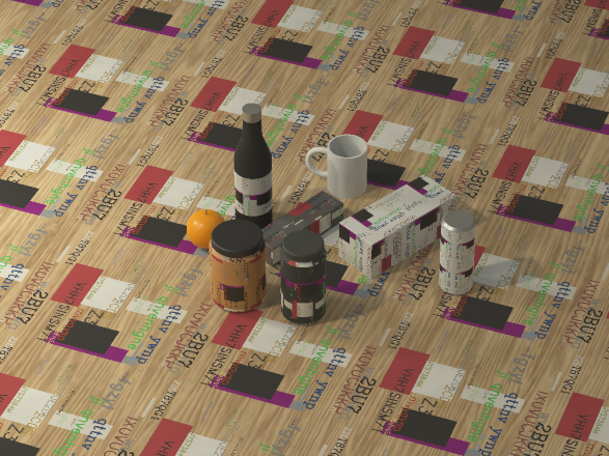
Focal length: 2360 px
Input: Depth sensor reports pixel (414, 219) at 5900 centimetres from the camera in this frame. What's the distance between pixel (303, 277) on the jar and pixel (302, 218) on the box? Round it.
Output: About 23 centimetres apart.
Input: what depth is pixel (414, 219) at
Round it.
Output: Roughly 371 centimetres. The 5900 centimetres figure must have the wrong number or unit.
